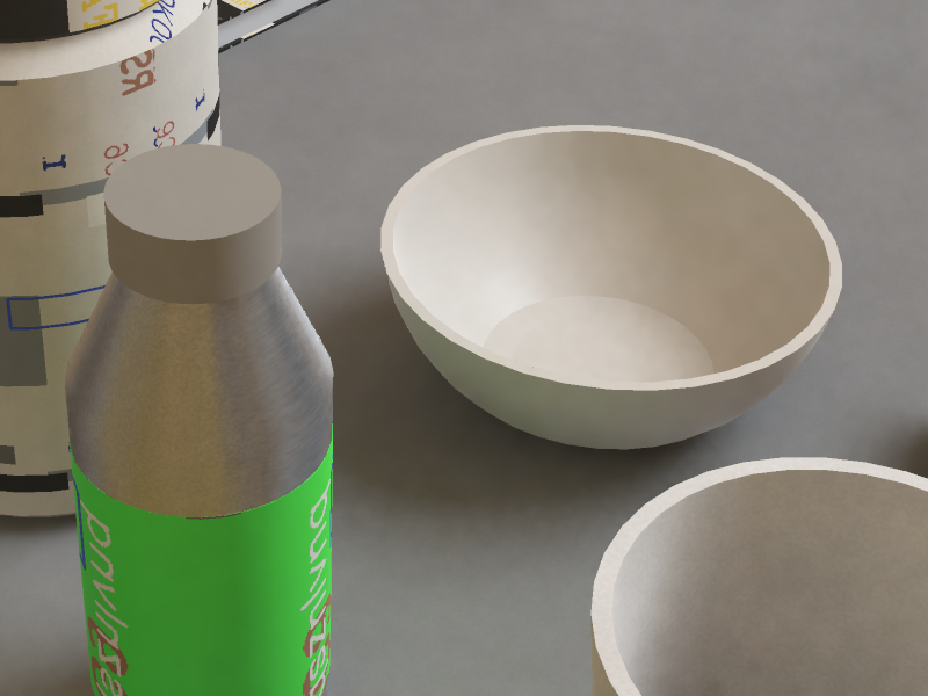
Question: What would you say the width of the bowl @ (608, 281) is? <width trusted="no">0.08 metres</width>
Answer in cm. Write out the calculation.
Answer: Depth ≈ 48.2 cm
Edge pixels: (390, 287), (841, 287)
Size in pixels = 841 - 390 = 451 px
Focal length ≈ 2020 px
True size = depth × size in pixels / focal length = 48.2 × 451 / 2020 = 10.8 cm
